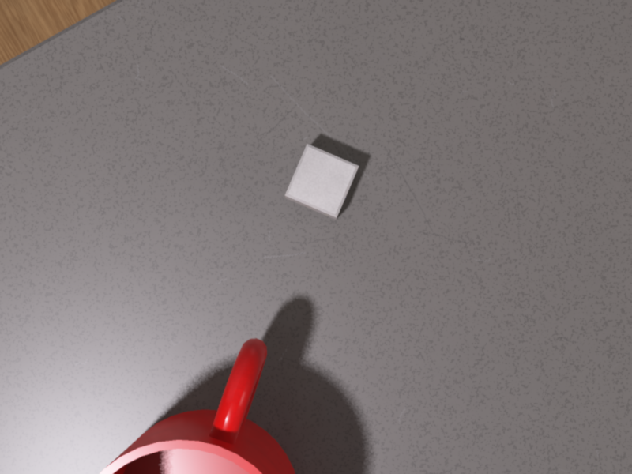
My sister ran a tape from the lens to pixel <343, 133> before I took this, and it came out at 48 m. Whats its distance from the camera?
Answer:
It looks closer to 0.597 m, so I'd double-check that 48 m.
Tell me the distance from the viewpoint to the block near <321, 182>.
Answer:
0.573 m.
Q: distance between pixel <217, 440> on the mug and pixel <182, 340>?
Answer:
0.104 m.
